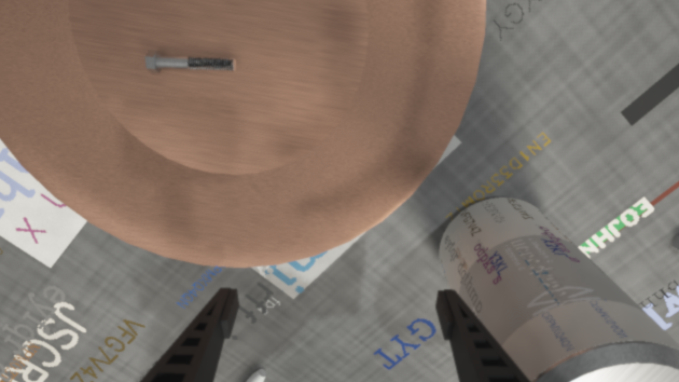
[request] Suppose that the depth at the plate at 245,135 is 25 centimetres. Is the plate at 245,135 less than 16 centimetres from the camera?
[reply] no
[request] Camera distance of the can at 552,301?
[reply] Along the camera's viewing axis, the can at 552,301 is 17.1 centimetres out.
